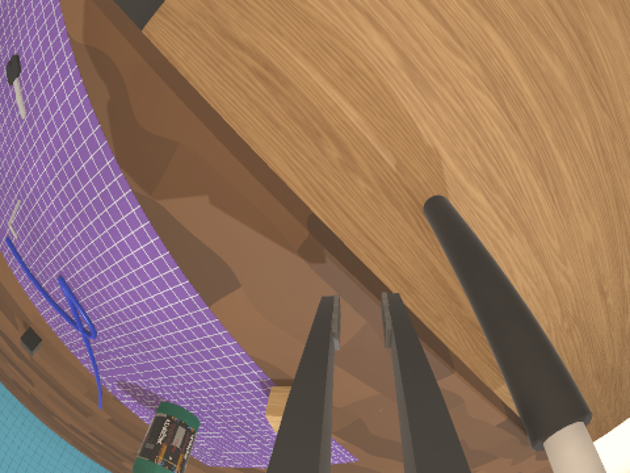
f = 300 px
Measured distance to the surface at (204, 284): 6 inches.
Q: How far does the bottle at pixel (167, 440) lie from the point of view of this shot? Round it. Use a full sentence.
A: The distance from the camera to the bottle at pixel (167, 440) is 7 inches.
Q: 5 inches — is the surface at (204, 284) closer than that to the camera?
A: No.
